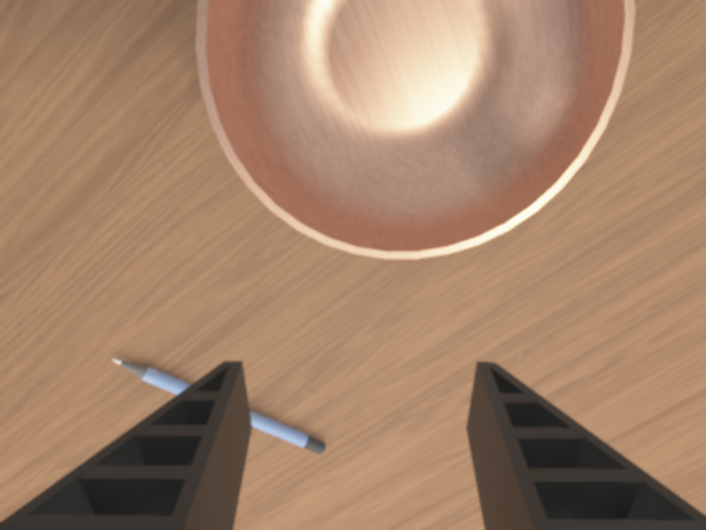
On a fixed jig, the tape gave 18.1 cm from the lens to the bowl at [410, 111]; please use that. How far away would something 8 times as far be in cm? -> 144.8
